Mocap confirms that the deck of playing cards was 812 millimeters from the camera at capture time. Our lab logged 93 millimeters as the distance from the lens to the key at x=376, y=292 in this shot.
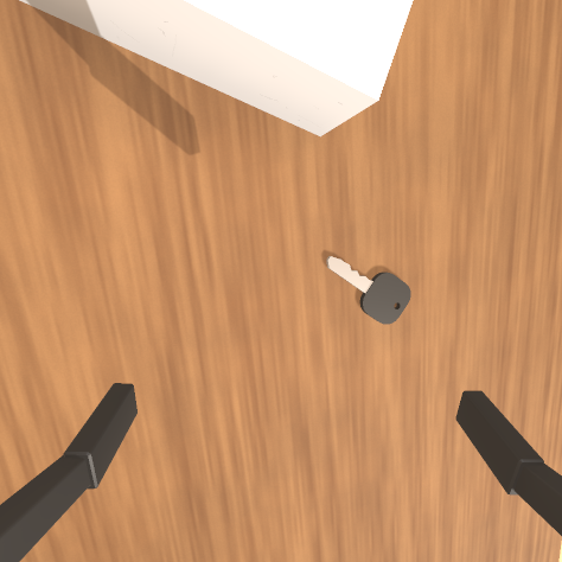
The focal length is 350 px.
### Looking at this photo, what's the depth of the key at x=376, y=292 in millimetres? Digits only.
93

